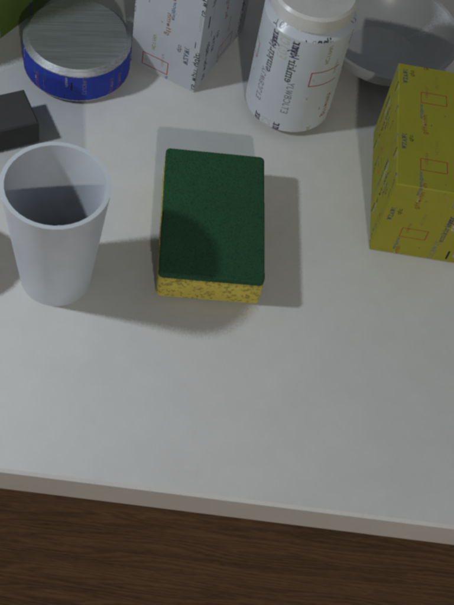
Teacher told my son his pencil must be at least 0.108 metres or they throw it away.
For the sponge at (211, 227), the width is 0.074 metres.
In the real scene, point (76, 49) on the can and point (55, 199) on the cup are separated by 0.163 metres, point to point.
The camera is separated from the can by 0.846 metres.
